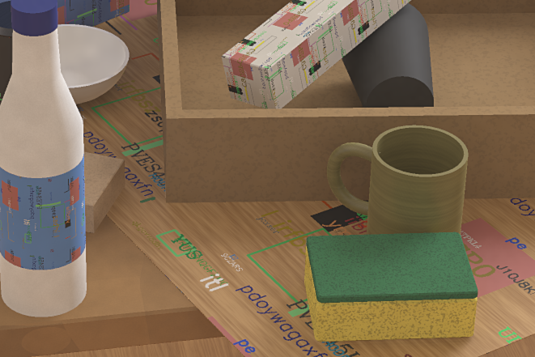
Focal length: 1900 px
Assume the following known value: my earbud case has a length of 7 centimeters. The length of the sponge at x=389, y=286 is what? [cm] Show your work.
Distance ≈ 128.8 cm
Endpoints: (306, 289), (475, 284)
Size in the image = √((475 - 306)² + (289 - 284)²) = 169 px
Physical size = distance × size in the image / focal length = 128.8 × 169 / 1900 = 11.5 cm
